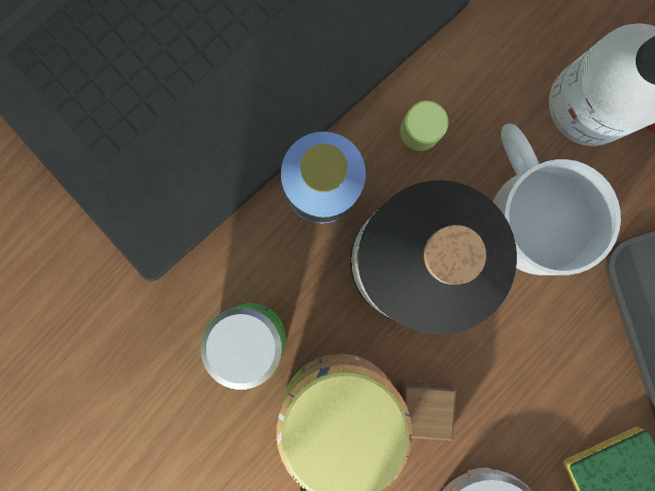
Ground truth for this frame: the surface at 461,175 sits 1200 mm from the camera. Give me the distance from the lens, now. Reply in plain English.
Measured from the camera, the surface at 461,175 is 1200 mm away.
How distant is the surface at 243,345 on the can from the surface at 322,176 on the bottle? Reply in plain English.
The 3D distance between the surface at 322,176 on the bottle and the surface at 243,345 on the can comes to 161 mm.
